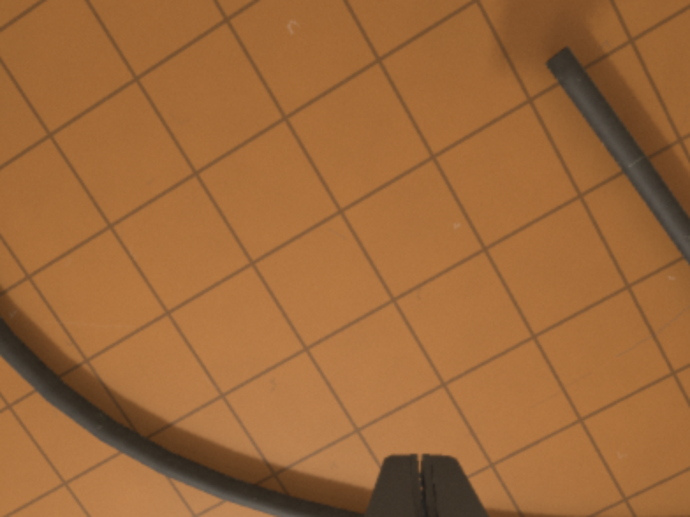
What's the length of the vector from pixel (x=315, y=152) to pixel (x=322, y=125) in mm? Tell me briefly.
Close to 7 mm.
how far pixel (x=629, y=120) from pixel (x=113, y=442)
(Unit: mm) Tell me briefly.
Looks like 156 mm.
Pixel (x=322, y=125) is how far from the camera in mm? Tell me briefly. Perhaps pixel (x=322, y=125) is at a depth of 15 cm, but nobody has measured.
Estimated at 153 mm.
